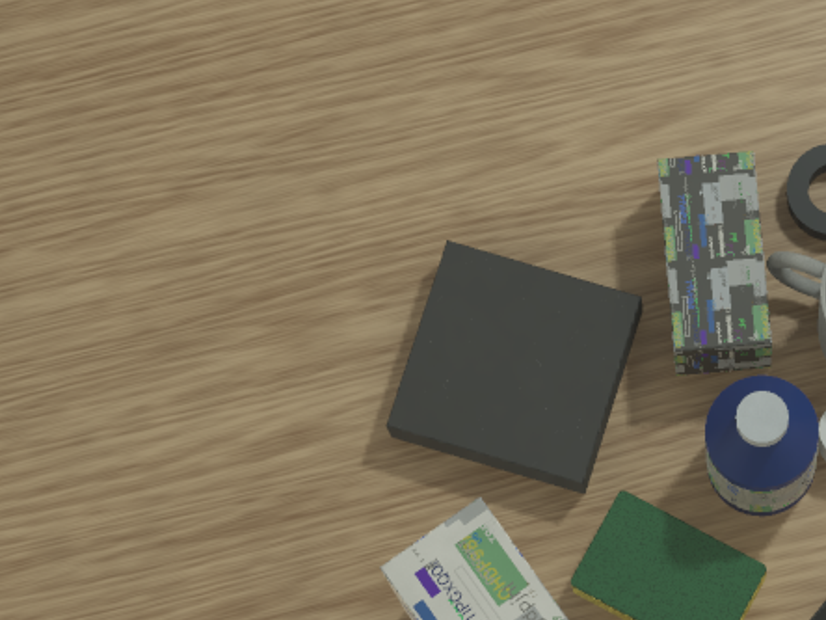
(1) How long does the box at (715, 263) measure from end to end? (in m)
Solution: 0.13 m
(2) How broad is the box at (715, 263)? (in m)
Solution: 0.06 m
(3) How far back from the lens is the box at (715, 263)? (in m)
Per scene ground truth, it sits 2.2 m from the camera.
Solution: 2.2 m
